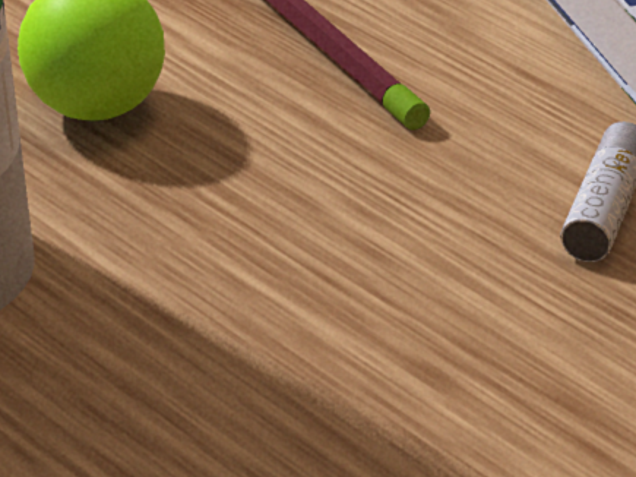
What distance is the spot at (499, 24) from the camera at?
~30.9 inches.

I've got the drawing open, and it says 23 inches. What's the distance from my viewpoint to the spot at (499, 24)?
23 inches.

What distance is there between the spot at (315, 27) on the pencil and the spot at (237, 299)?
~3.7 inches.

